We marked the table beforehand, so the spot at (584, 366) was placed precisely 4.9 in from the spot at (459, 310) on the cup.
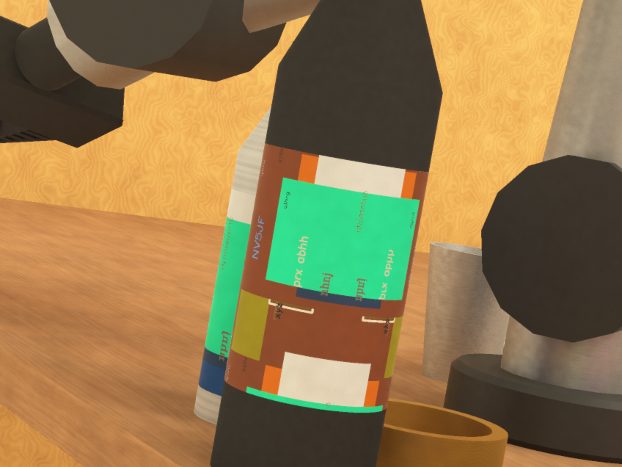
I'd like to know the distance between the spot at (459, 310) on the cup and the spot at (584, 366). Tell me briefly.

4.9 in, as you mentioned.

